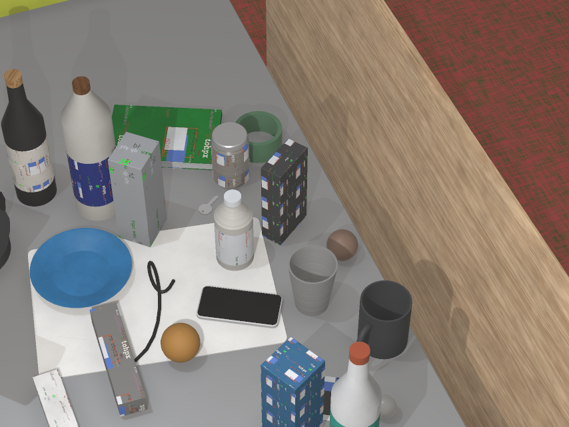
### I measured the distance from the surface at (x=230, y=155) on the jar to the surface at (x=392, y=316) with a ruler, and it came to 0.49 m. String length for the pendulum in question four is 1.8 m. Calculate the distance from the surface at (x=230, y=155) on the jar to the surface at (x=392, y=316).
0.49 m.

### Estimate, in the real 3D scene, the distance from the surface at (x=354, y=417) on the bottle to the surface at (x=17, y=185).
Roughly 0.97 m.

